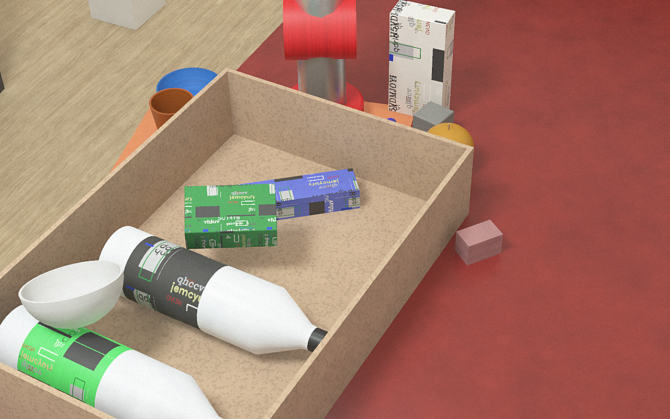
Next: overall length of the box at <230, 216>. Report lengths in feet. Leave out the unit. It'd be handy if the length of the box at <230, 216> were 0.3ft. 0.4
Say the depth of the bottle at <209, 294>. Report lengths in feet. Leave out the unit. 4.5
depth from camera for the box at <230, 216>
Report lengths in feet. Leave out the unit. 4.7
